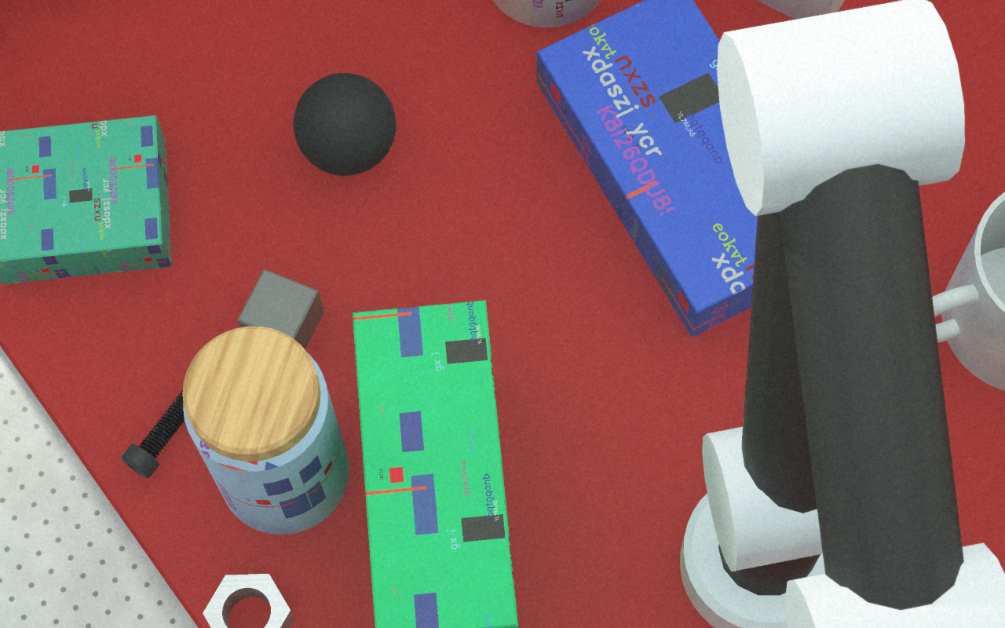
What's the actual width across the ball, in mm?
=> 56
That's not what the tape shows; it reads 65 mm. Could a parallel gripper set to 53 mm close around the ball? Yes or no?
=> no
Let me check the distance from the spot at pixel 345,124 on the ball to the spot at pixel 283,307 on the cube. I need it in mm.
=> 122
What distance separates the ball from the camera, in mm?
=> 1223
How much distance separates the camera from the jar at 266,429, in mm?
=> 1046
